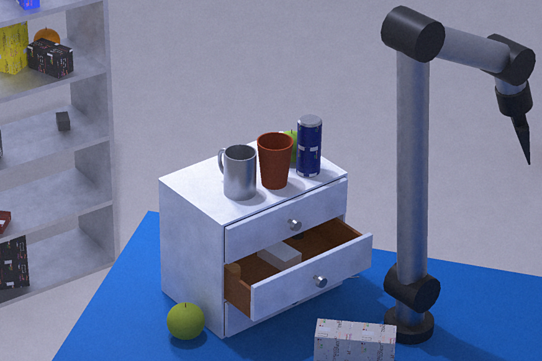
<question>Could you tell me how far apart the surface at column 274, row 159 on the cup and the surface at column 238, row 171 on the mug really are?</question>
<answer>Around 0.3ft</answer>
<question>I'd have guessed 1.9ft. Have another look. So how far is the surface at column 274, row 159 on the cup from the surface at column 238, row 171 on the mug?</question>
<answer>Around 0.3ft</answer>
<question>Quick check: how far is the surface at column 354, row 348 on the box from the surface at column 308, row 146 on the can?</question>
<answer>Around 1.5ft</answer>
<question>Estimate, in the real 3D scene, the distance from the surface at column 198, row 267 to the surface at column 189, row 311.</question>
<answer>Around 0.3ft</answer>
